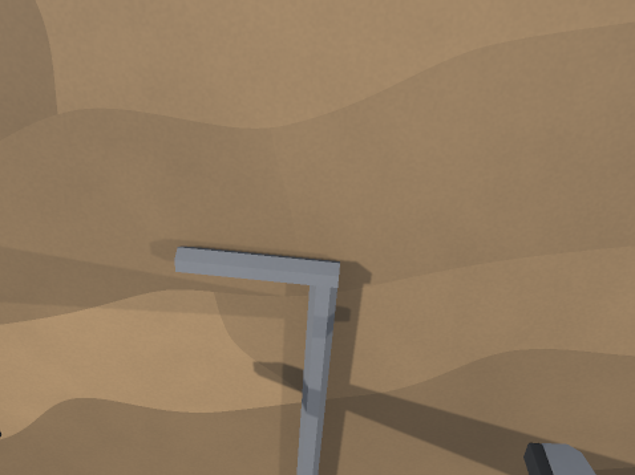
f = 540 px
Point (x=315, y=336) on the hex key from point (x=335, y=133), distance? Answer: 44mm
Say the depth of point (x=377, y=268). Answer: 109mm
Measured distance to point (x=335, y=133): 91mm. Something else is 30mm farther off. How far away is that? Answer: 121mm
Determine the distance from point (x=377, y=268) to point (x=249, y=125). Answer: 38mm
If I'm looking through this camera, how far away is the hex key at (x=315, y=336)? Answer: 111mm
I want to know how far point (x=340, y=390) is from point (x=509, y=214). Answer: 58mm
